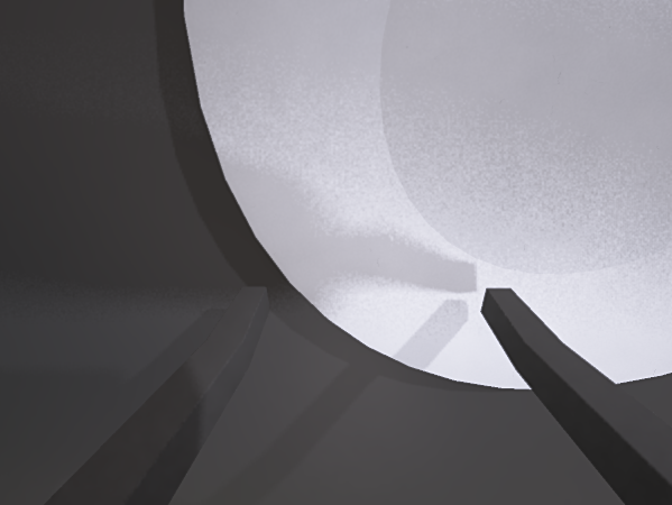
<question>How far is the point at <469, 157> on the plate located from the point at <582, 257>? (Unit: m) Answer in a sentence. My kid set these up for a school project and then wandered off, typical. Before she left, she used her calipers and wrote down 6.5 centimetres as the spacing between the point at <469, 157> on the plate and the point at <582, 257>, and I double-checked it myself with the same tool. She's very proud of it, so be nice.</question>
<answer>The stated value is 0.065m.</answer>
